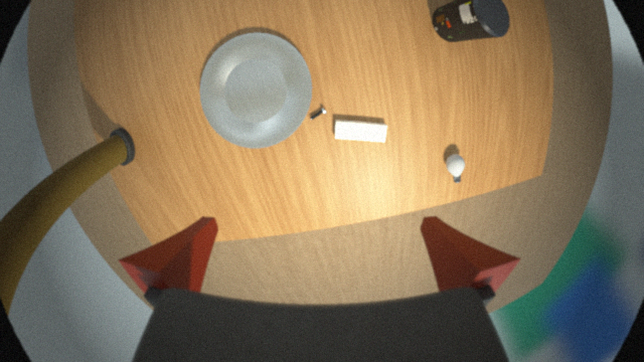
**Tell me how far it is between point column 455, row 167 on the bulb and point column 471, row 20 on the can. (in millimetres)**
Roughly 249 mm.

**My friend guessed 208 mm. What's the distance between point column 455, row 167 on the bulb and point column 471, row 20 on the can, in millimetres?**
Roughly 249 mm.

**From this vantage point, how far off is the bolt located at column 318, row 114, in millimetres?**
Roughly 320 mm.

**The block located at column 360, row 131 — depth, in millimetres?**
Roughly 325 mm.

